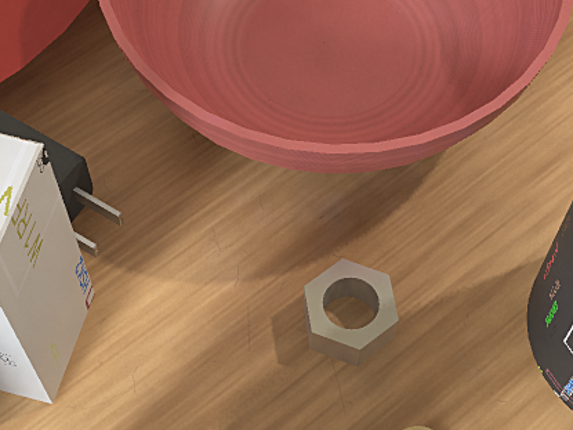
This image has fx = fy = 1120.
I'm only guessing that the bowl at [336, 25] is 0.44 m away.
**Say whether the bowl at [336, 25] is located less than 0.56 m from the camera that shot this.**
yes

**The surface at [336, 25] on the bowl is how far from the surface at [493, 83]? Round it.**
0.06 m

